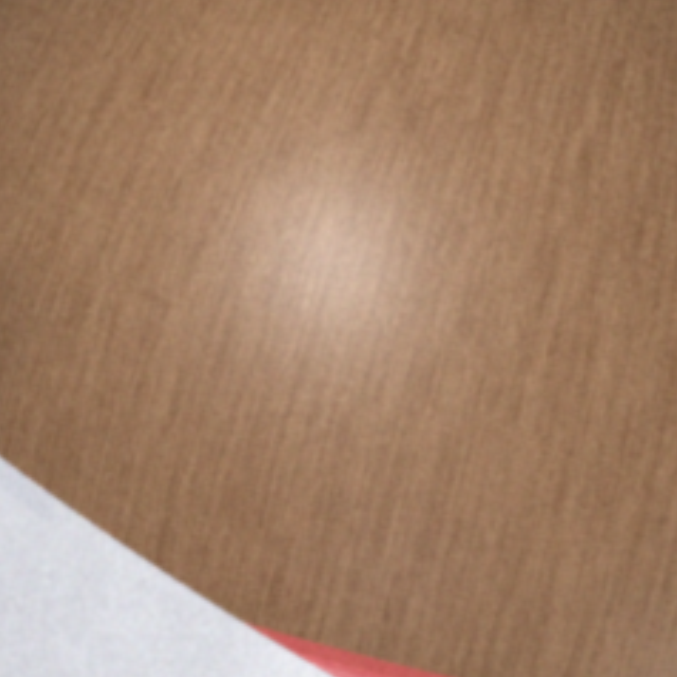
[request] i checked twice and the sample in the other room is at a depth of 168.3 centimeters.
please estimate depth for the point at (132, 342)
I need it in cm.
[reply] 117.4
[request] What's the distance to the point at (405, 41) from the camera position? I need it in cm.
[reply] 128.1
